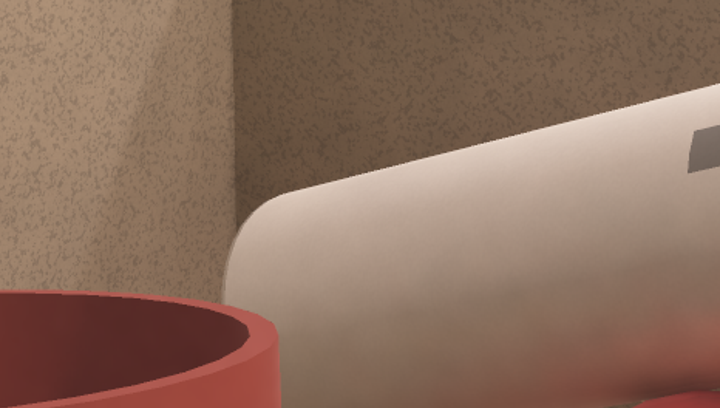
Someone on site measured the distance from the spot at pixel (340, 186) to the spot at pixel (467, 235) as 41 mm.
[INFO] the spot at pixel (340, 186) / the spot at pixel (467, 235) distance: 41 mm
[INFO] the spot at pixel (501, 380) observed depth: 413 mm
